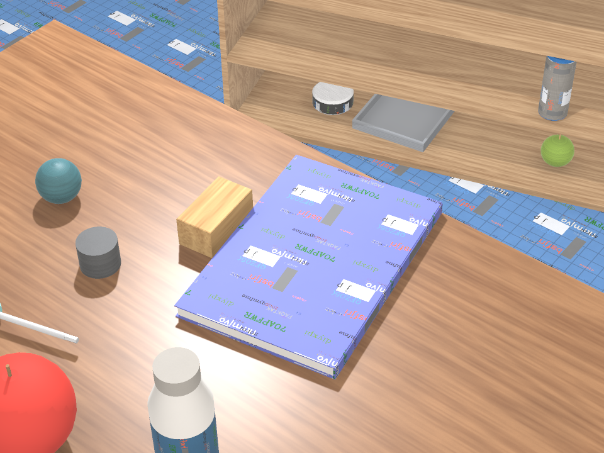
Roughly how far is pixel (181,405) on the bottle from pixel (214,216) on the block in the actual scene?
About 0.26 m apart.

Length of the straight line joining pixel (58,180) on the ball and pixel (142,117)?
Looks like 0.144 m.

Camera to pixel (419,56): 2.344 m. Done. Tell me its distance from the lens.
The camera is 2.344 m from pixel (419,56).

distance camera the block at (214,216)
0.998 m from the camera.

